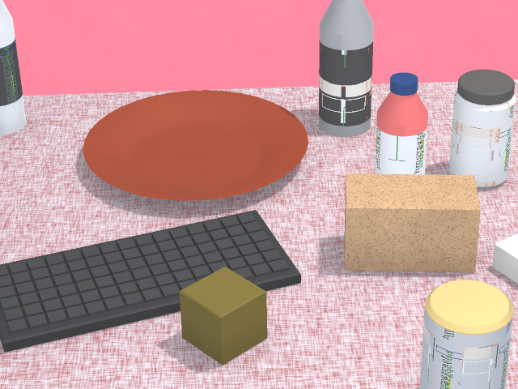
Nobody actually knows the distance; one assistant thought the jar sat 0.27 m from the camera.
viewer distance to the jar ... 1.38 m
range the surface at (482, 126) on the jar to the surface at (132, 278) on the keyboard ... 0.42 m
